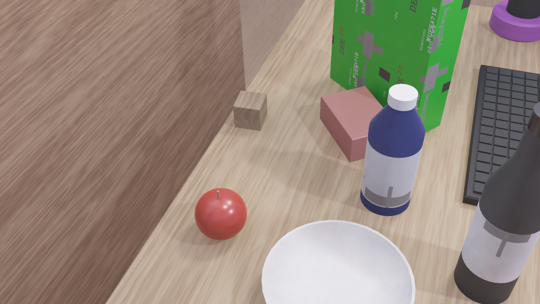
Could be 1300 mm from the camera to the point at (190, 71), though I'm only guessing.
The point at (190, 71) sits 1058 mm from the camera.
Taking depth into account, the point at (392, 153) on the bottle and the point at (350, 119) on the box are 150 mm apart.
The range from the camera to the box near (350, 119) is 722 mm.
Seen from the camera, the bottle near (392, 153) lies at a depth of 582 mm.
